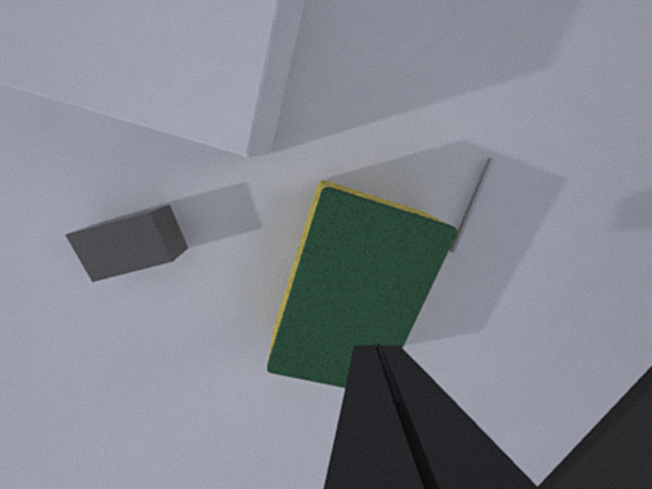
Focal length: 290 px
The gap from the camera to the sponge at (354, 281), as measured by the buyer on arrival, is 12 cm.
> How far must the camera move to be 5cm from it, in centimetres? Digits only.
7
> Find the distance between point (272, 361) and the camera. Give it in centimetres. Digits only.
13
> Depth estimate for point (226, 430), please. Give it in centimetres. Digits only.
18.1
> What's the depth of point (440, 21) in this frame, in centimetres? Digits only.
12
